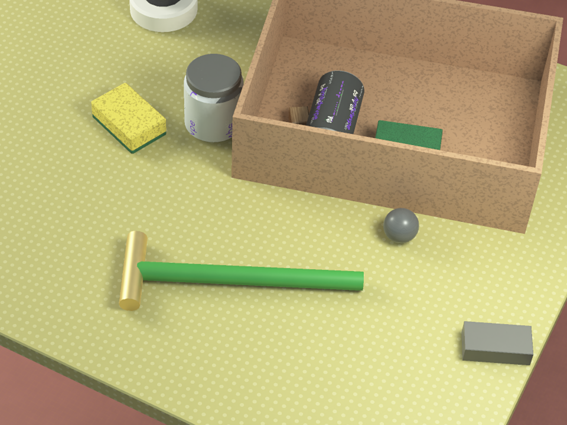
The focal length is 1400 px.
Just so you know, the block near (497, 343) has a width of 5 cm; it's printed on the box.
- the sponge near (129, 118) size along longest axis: 10 cm
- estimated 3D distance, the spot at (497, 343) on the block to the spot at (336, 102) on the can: 42 cm
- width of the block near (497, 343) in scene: 5 cm
